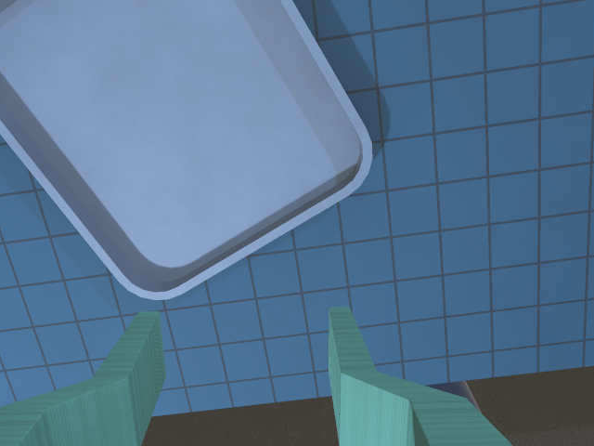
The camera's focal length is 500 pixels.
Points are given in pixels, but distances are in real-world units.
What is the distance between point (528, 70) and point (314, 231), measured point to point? 166 millimetres
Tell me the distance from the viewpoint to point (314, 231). 338 millimetres
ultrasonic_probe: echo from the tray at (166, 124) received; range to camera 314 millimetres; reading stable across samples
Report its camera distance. 314 millimetres
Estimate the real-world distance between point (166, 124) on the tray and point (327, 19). 117 millimetres
